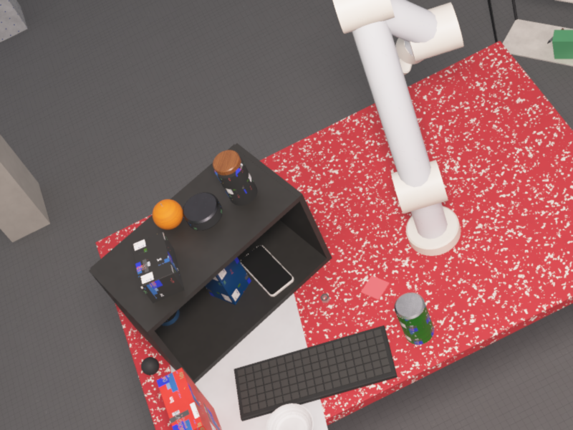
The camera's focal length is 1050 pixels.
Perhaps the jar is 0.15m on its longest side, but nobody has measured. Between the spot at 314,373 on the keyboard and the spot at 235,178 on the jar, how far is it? The spot at 235,178 on the jar and the spot at 314,373 on the keyboard are 0.47m apart.
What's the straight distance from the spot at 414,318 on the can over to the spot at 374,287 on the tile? Between the spot at 414,318 on the can and the spot at 374,287 on the tile, the distance is 0.22m.
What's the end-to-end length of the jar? Along its longest axis, the jar measures 0.13m.
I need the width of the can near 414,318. The physical width of the can near 414,318 comes out to 0.06m.
